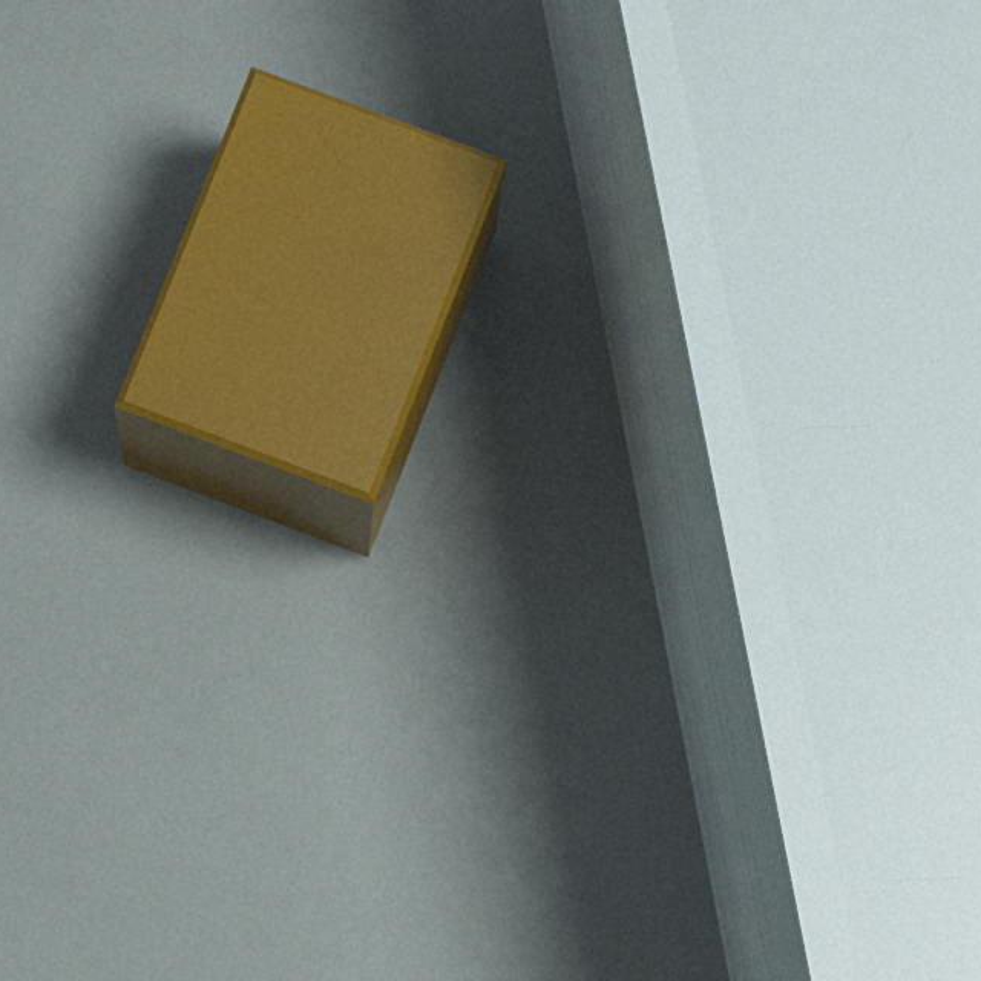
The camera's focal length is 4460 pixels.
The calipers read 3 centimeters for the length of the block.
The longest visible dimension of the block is 3 centimeters.
